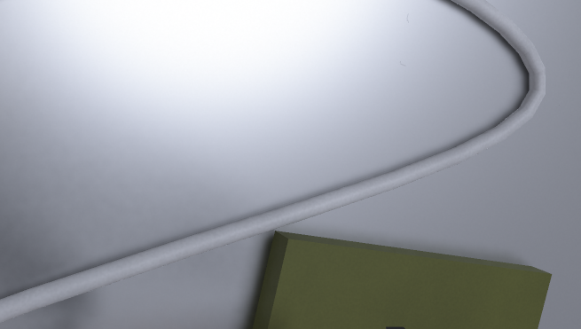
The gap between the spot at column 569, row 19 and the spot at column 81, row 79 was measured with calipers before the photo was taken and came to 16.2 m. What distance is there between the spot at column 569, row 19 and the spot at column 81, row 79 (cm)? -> It looks closer to 16.2 cm, so I'd double-check that 16.2 m.
